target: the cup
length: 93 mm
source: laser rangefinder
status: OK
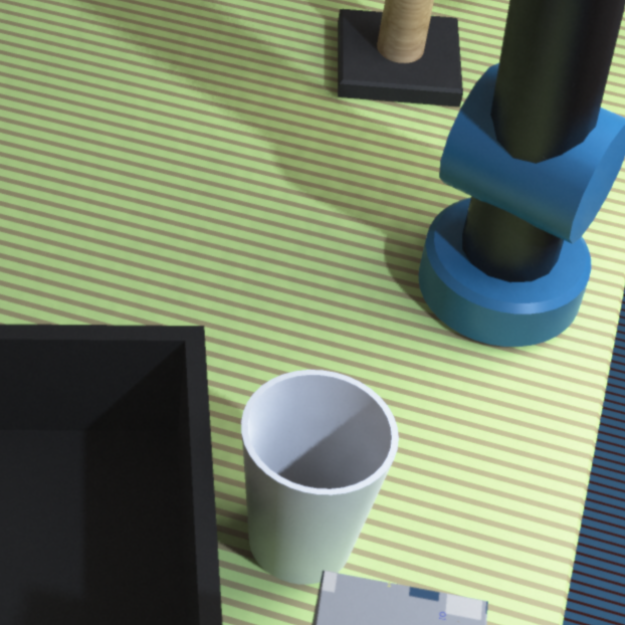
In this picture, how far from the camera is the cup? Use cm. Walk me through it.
Physical size ≈ 9.3 cm, as given
Edge pixels: (259, 564), (345, 376)
Size in pixels = √((345 - 259)² + (564 - 376)²) = 207 px
Focal length ≈ 1770 px
Distance from the camera = focal length × physical size / size in pixels = 1770 × 9.3 / 207 = 79.5 cm
